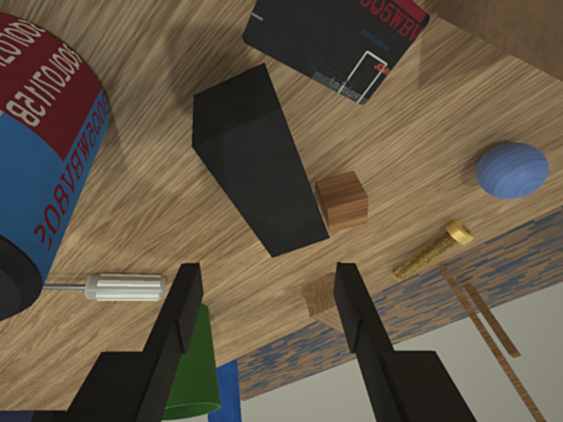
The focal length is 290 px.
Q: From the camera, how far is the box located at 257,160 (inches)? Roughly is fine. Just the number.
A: 5
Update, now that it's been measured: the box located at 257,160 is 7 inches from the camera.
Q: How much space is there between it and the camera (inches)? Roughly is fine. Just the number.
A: 7
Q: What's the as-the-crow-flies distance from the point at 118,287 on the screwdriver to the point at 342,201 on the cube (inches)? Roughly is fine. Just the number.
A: 11
